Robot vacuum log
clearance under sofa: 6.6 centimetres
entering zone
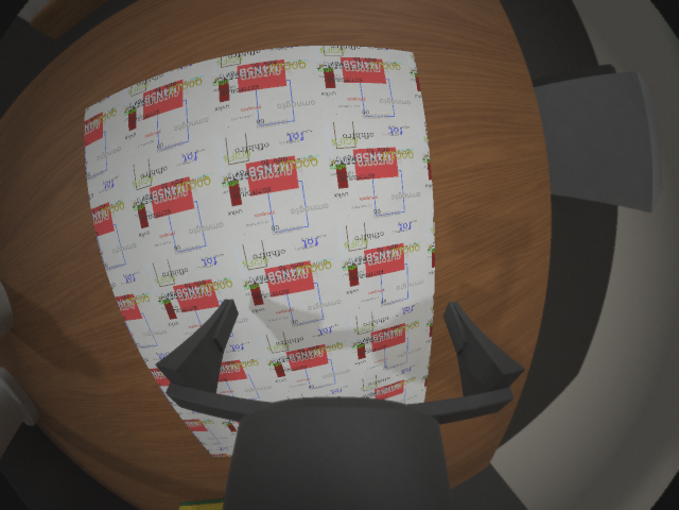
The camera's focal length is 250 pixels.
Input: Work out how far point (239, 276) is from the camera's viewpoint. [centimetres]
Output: 12.9 centimetres
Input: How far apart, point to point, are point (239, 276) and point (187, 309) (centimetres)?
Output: 4 centimetres
